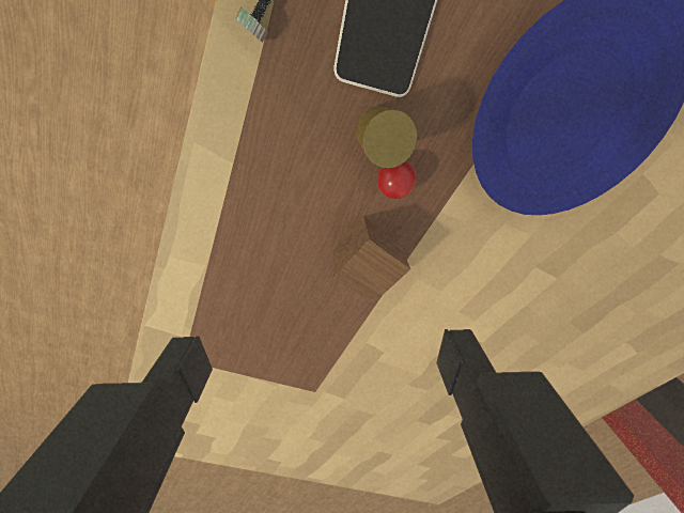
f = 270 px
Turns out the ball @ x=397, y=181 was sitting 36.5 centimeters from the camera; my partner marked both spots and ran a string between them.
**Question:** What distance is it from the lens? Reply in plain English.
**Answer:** That's 36.5 centimeters.

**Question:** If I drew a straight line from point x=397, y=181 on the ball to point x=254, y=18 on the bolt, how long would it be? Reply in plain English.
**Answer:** 24.5 centimeters

